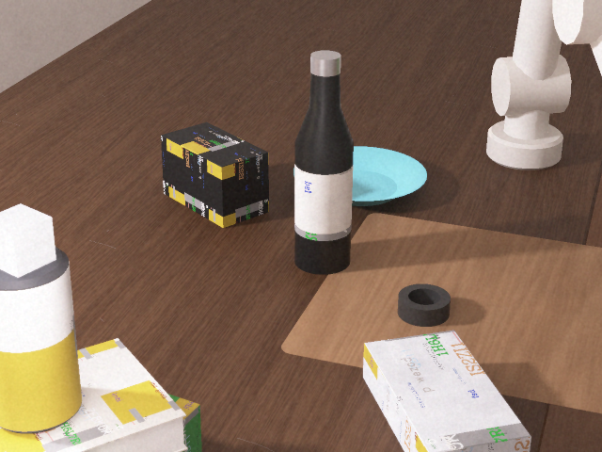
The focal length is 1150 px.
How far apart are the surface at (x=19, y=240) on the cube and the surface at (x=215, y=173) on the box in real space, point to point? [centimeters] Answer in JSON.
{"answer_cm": 54.8}
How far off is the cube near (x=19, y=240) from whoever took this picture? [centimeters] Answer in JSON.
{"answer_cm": 75.3}
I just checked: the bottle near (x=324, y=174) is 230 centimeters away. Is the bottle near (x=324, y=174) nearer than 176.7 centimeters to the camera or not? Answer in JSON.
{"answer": false}
